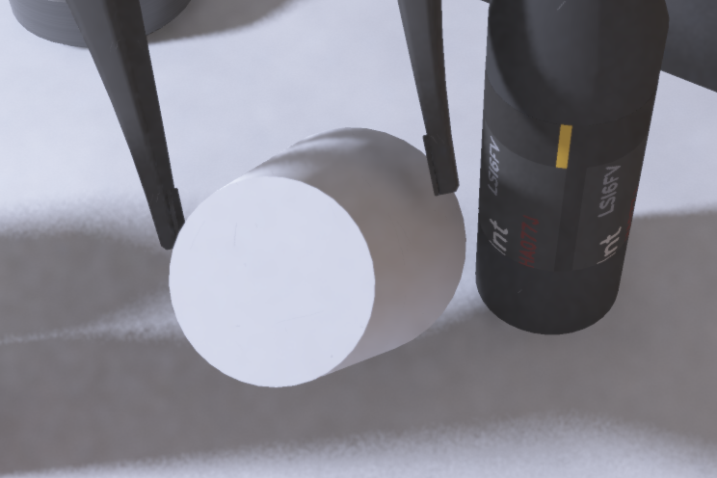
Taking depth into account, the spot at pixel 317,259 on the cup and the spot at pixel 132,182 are 9.2 inches apart.
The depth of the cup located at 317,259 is 13.3 inches.
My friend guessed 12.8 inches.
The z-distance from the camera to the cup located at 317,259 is 13.3 inches.
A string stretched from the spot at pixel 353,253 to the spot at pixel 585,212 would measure 5 inches.
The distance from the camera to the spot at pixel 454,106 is 22.7 inches.
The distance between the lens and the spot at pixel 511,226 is 17.6 inches.
